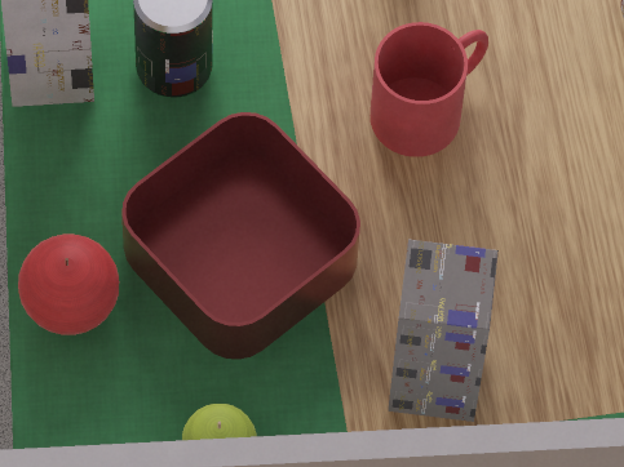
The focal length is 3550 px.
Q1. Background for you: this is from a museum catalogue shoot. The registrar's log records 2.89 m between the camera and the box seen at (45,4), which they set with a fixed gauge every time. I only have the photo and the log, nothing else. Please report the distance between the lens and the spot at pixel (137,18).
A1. 2.96 m

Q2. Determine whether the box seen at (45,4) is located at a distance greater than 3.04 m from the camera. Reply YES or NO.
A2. NO

